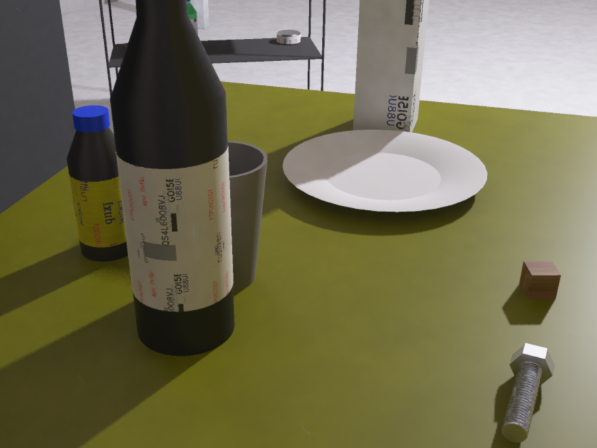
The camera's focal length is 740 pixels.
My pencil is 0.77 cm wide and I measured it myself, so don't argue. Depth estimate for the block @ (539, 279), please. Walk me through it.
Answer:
True size ≈ 3.1 cm
Endpoints: (520, 279), (559, 279)
Apparent size = 559 − 520 = 39 px
Depth = focal length × true size ÷ apparent size = 740 × 3.1 ÷ 39 = 58.8 cm
